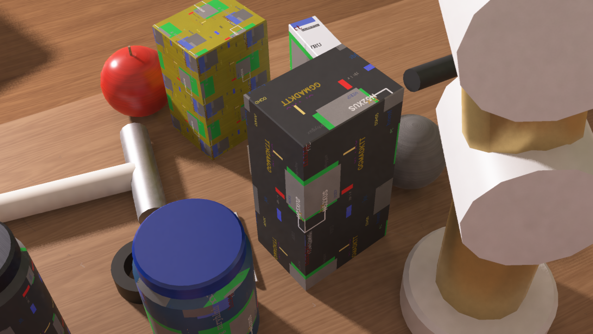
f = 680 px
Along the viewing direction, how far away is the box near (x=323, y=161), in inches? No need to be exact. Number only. 18
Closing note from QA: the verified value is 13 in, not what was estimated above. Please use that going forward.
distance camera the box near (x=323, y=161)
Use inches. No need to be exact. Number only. 13
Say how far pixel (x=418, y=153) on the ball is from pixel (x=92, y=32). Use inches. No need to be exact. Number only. 50
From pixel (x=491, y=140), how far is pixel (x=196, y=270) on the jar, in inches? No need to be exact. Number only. 6
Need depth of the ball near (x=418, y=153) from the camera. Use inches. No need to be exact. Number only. 16
